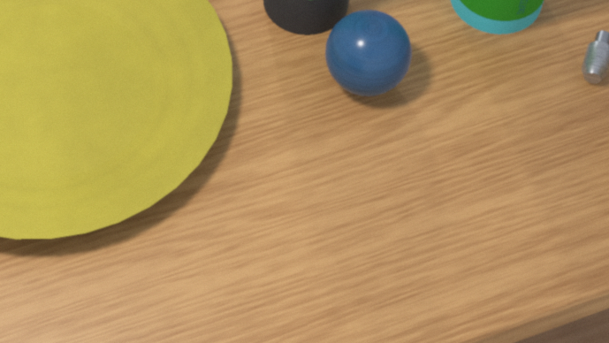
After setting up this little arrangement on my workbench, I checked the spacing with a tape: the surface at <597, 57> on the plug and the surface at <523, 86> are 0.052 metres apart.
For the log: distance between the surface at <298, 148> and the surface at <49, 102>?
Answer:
It comes to 0.169 metres.
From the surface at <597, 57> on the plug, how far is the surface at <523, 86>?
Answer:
Using the given value, 0.052 metres.
